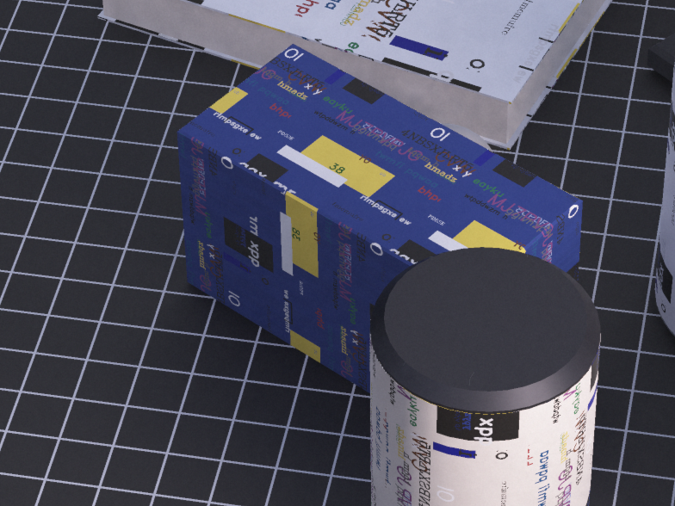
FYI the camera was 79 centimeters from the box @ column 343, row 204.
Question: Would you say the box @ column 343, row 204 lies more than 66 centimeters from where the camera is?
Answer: yes

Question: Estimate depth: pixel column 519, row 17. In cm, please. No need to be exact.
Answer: 91

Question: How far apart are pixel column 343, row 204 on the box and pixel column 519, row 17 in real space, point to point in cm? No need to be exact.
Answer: 14

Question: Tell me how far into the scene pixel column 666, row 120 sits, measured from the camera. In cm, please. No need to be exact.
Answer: 90

